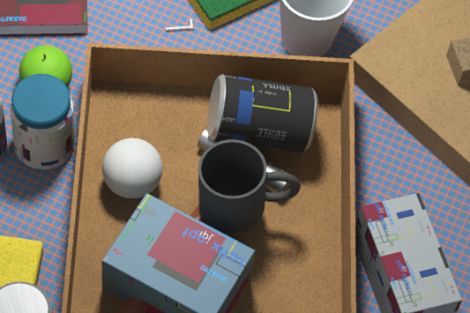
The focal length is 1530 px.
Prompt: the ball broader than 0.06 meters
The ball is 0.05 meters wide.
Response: No.

